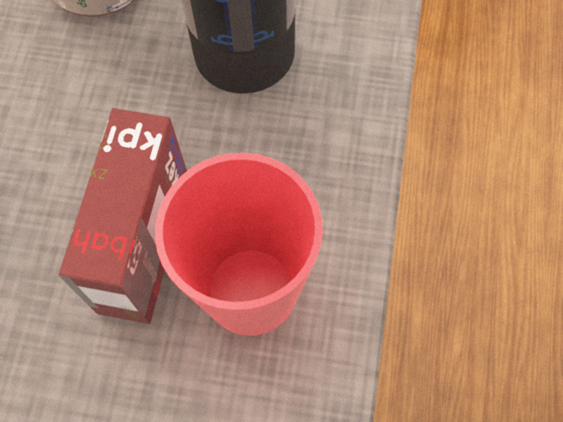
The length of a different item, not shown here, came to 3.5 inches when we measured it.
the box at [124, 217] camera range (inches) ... 12.7
